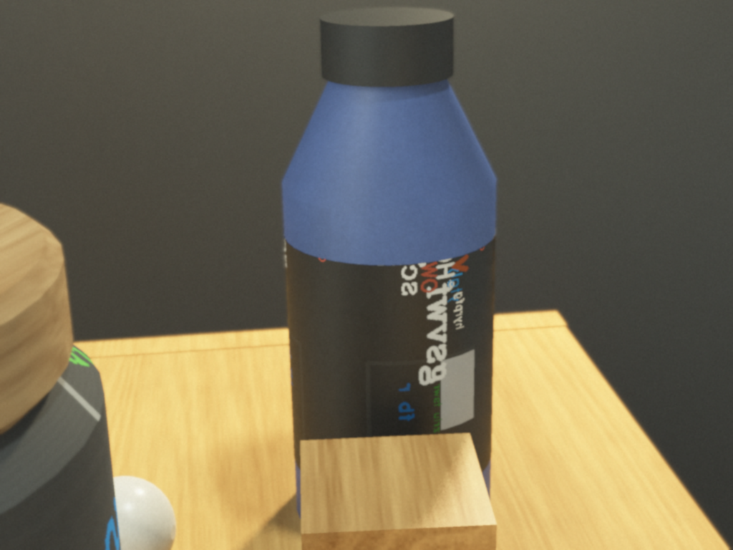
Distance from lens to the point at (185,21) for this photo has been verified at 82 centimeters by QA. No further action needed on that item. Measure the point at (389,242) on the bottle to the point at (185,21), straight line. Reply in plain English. It comes to 53.1 centimeters.
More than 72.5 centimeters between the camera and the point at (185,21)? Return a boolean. True
